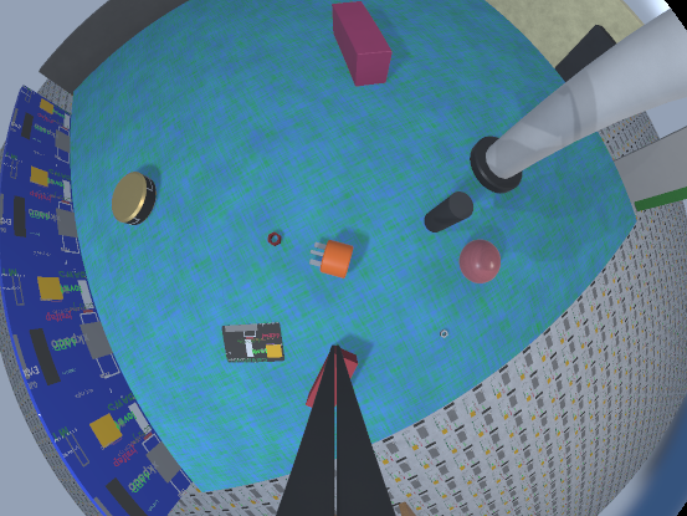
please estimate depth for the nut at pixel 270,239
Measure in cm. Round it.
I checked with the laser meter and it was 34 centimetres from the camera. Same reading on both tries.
It's 34 centimetres away.
